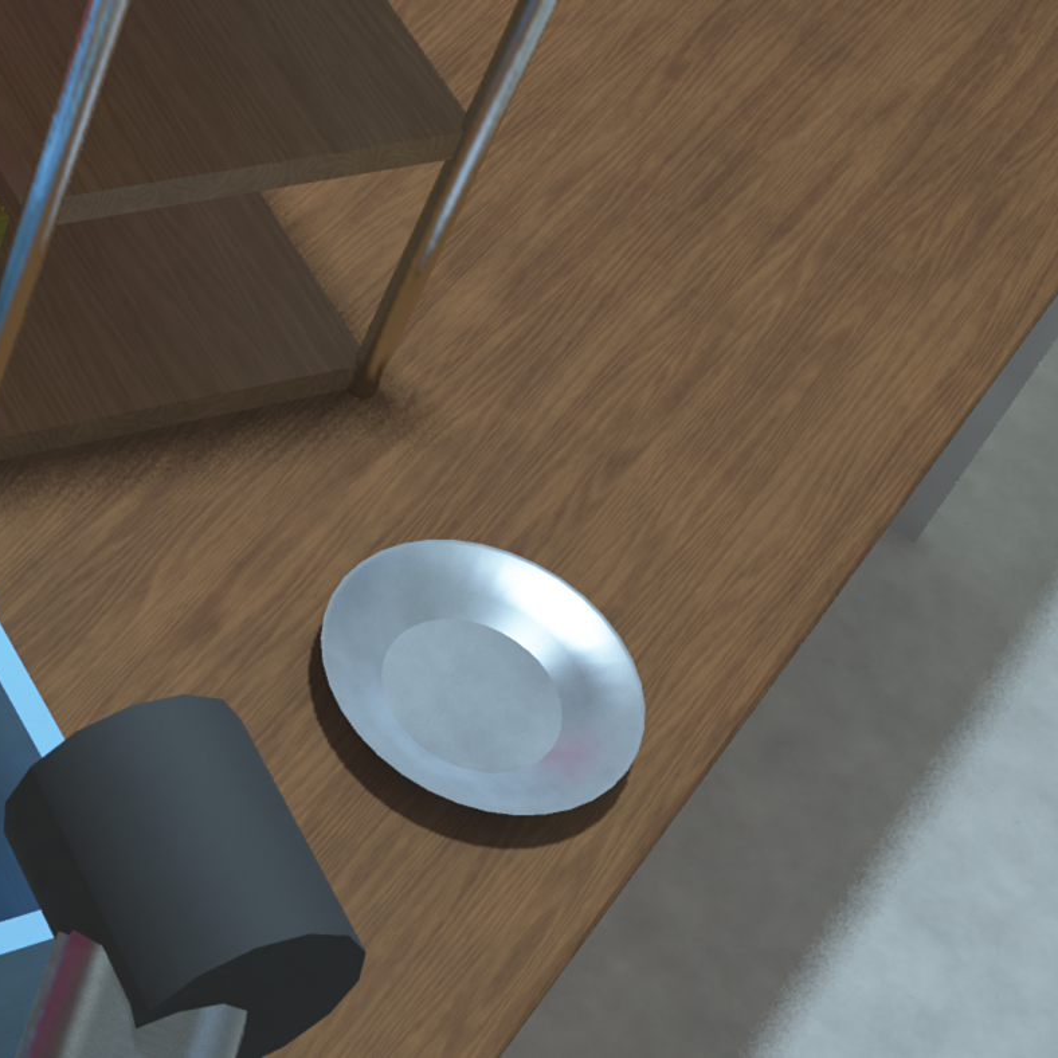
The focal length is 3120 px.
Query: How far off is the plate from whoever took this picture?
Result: around 4.8 ft
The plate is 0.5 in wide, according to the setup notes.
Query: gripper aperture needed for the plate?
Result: That 0.5 in doesn't fit this picture. I'd estimate 0.5 ft.
